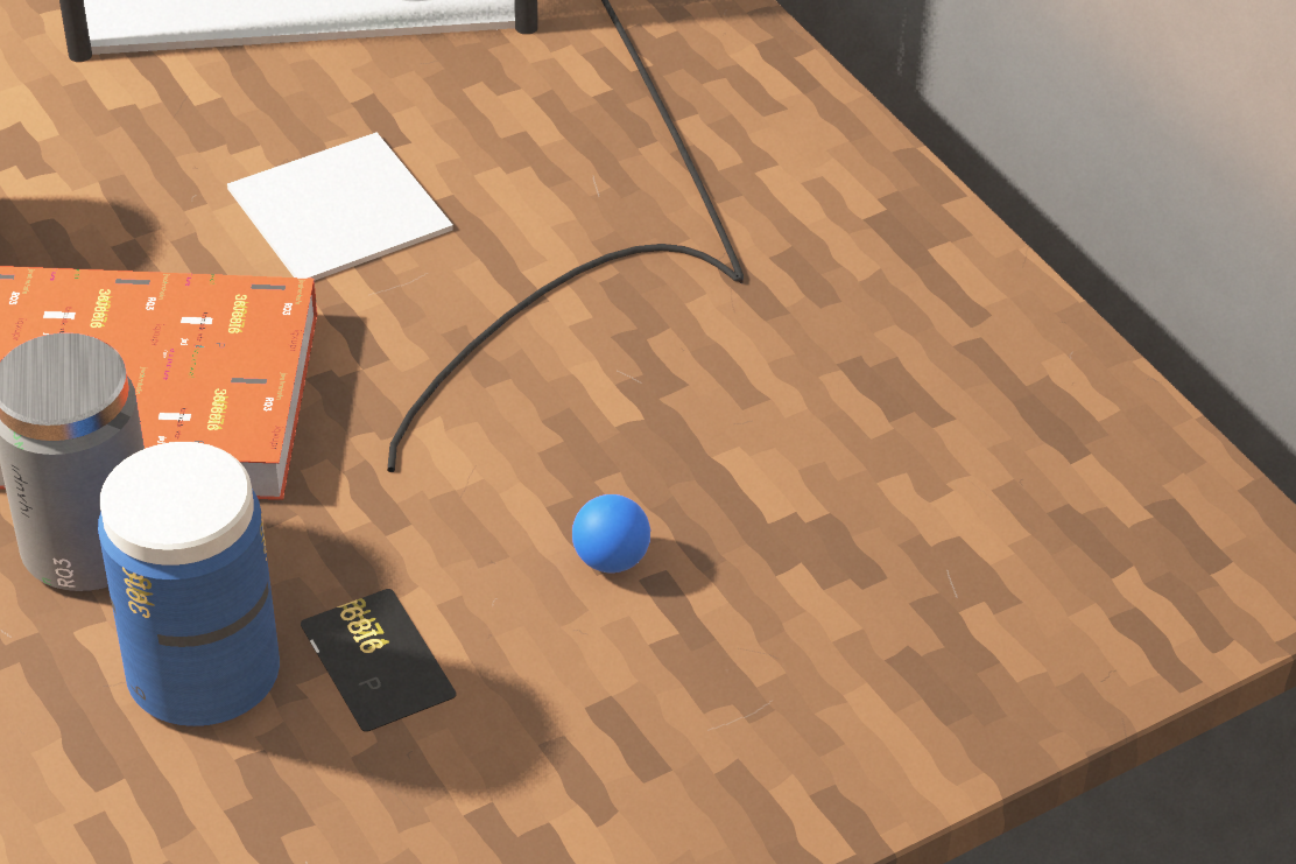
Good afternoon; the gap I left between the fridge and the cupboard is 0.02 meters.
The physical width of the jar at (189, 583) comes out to 0.08 meters.
